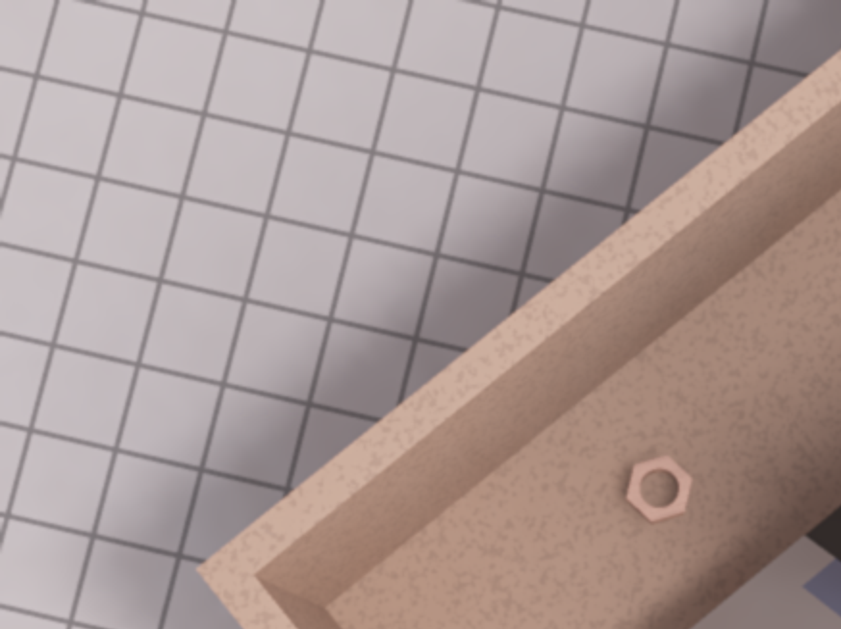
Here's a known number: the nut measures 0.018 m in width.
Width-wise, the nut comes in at 0.018 m.
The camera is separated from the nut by 0.633 m.
